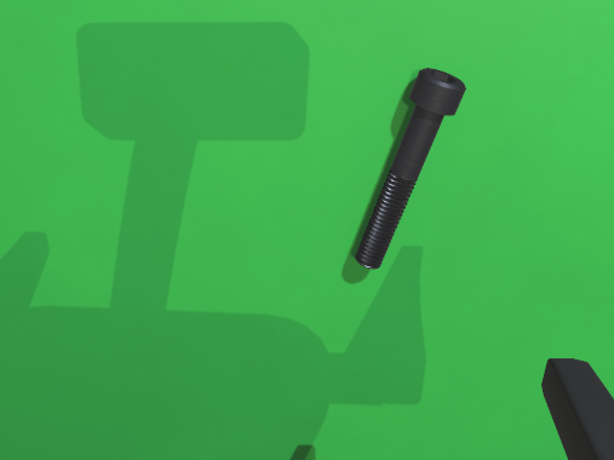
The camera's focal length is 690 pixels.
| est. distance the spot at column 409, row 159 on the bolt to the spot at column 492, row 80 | 2.9 centimetres. |
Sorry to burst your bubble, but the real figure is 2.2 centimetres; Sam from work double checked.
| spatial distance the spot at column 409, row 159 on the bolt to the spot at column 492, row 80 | 2.2 centimetres. |
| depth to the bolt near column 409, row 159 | 13.2 centimetres. |
